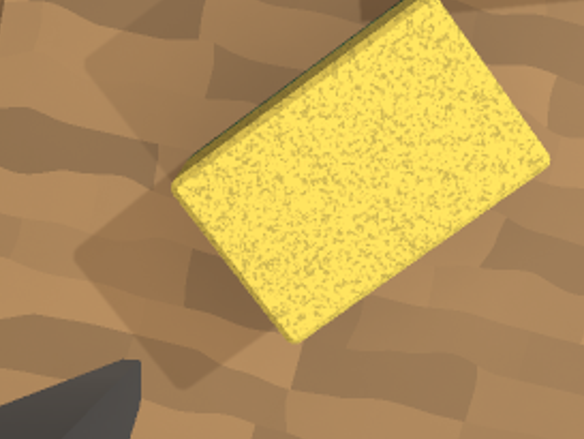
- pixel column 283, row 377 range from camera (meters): 0.287
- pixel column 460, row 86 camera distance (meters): 0.223
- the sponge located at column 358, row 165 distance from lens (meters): 0.228
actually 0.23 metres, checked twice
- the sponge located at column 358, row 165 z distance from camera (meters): 0.23
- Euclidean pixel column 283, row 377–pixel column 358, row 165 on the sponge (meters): 0.092
